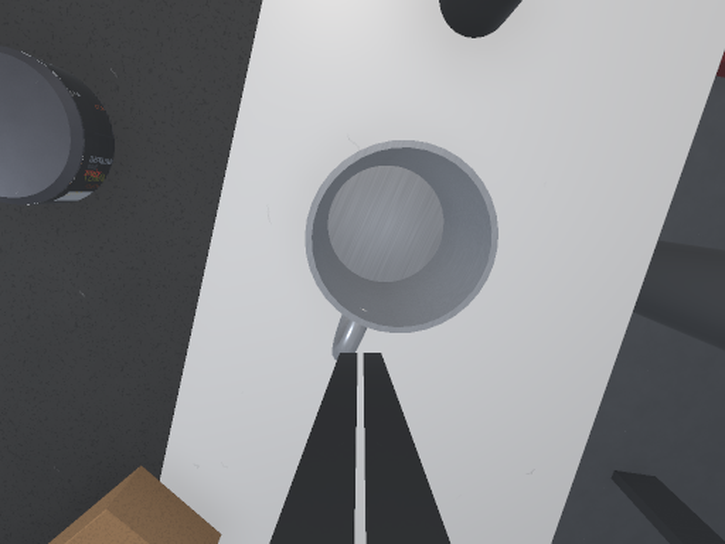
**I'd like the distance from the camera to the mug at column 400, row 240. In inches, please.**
9.7

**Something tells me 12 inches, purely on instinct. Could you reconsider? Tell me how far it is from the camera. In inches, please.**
9.7

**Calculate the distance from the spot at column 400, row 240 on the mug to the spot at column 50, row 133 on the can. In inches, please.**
8.4

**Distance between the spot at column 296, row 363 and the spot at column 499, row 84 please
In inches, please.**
9.4

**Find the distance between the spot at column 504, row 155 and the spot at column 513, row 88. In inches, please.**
1.6

